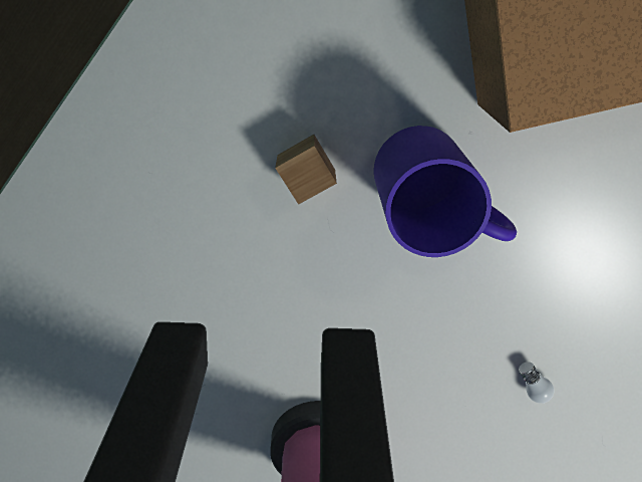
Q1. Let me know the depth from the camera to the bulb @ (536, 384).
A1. 526 mm

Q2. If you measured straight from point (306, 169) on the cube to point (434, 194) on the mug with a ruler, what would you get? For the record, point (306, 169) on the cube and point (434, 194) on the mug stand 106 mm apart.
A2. 106 mm

